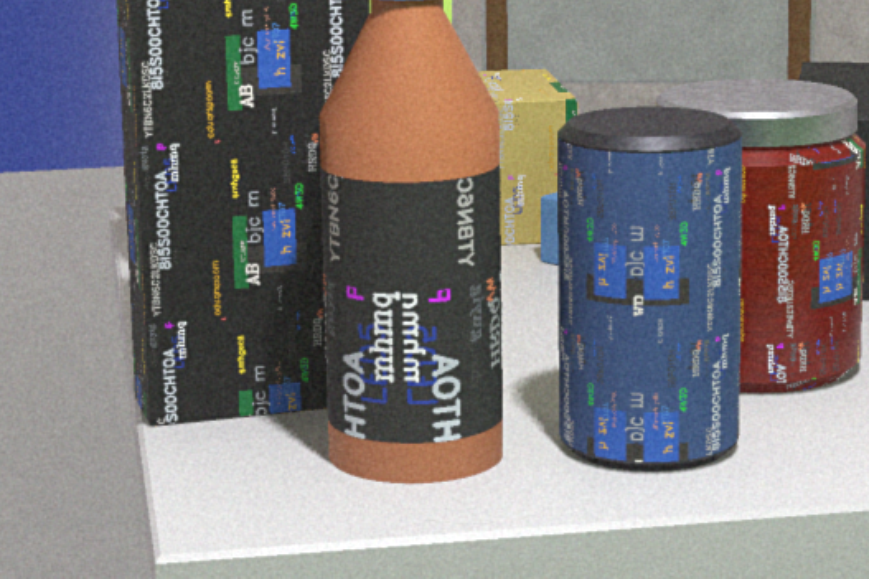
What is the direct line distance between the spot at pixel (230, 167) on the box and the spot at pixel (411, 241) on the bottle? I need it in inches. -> 4.1 in
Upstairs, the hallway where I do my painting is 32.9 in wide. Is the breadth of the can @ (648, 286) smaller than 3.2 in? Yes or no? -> Yes
